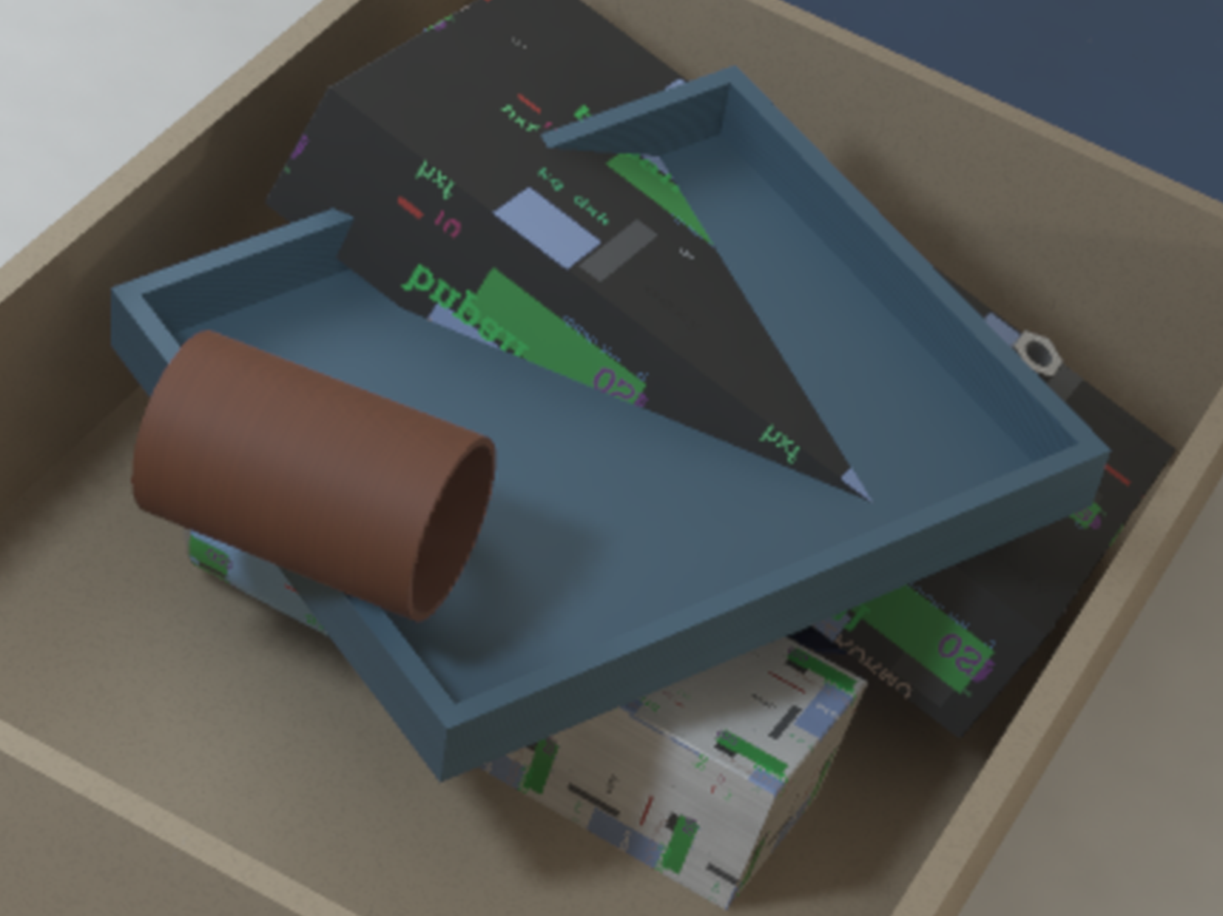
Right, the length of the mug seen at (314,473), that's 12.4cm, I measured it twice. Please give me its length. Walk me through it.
Actual span = 12.4 cm (your figure)
There's nothing to calculate: the length is 12.4 cm.
